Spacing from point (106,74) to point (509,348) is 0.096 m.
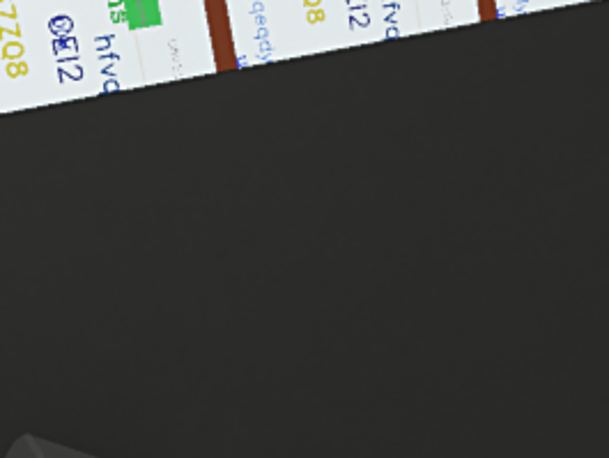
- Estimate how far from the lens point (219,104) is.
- ~0.203 m
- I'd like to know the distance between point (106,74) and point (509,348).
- 0.096 m
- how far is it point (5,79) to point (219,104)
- ~0.037 m
